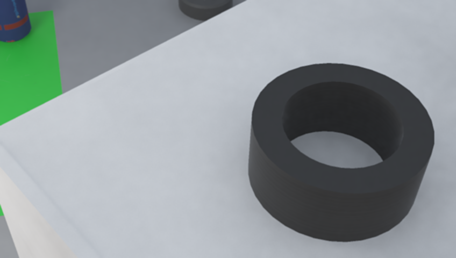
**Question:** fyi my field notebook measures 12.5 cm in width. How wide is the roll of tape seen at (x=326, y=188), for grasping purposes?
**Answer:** My estimate is 10.7 cm.

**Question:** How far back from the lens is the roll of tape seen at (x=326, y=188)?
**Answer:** Around 38.4 cm.

